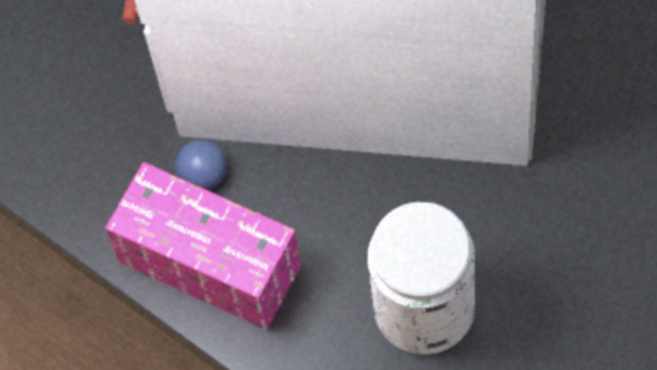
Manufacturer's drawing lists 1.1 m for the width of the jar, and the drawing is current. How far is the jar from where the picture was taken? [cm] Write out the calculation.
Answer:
1.1 m can't be right, so I'll go by the picture.
Actual size: about 7.9 cm
Edge pixels: (370, 278), (473, 278)
Size in the image = 473 - 370 = 103 px
Focal length: about 2300 px
Depth = focal length * actual size / size in the image = 2300 * 7.9 / 103 = 176.4 cm
